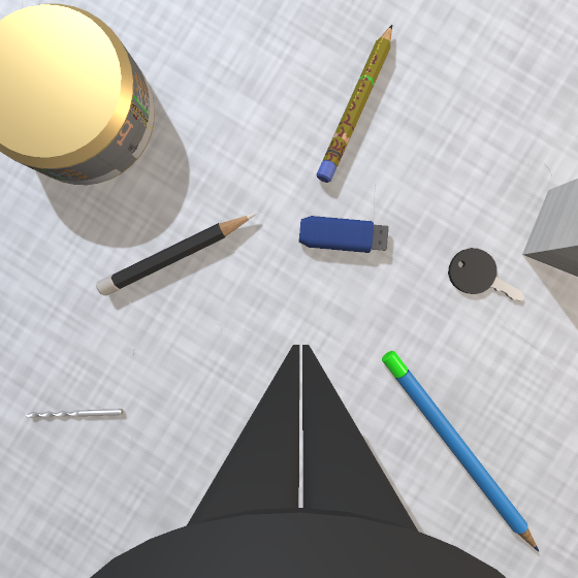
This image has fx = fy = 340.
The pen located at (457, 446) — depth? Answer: 19 centimeters
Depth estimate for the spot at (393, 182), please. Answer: 20.1 centimeters
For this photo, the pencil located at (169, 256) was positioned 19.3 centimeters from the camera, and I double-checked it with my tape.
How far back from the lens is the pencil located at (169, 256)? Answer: 19.3 centimeters
